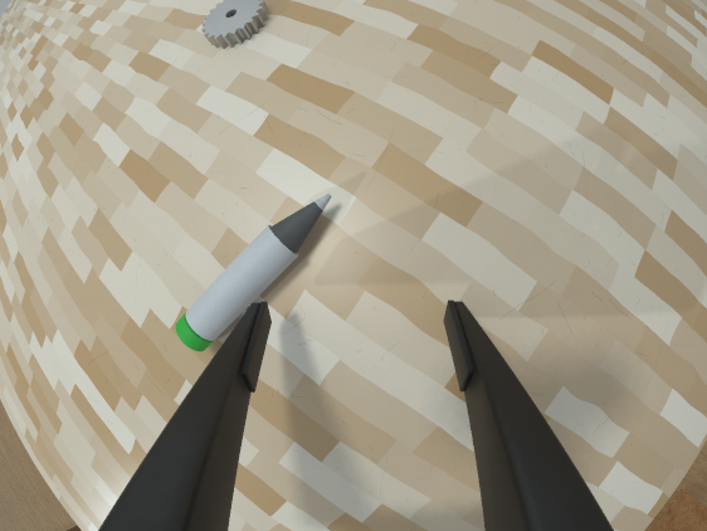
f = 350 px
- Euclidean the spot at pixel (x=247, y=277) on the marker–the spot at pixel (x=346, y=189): 2.2 in
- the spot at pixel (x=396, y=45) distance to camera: 5.9 in
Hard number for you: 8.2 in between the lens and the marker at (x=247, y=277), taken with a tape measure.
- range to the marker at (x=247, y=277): 8.2 in
